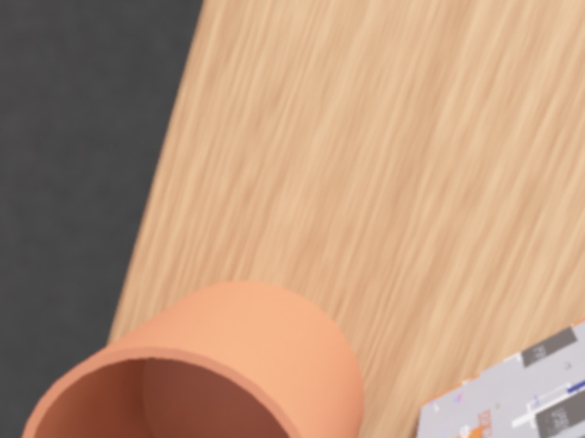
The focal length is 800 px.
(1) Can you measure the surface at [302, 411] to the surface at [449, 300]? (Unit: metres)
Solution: about 0.088 m
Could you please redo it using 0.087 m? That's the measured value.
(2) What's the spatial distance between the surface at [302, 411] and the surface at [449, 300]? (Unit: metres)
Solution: 0.087 m
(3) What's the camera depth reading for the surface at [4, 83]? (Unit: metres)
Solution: about 0.612 m
